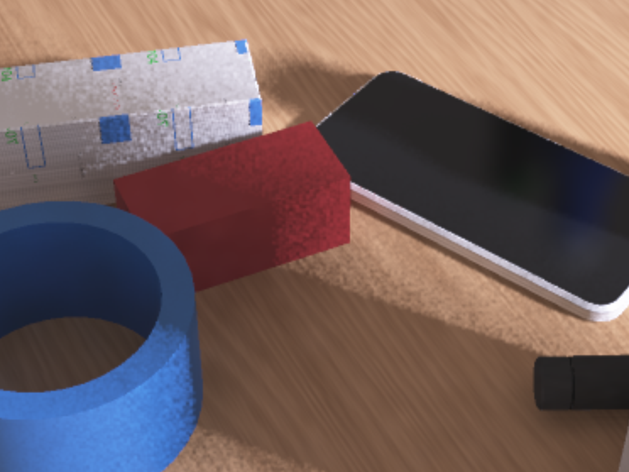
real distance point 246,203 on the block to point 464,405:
10.6 centimeters
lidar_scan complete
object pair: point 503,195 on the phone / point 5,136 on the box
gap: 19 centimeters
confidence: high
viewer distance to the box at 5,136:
55.8 centimeters
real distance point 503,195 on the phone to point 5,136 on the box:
19 centimeters
